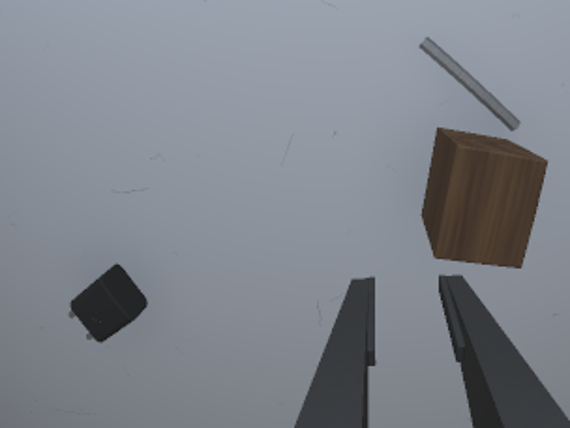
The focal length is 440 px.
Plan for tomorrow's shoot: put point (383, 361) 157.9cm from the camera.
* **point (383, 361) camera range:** 25.5cm
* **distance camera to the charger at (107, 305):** 25cm
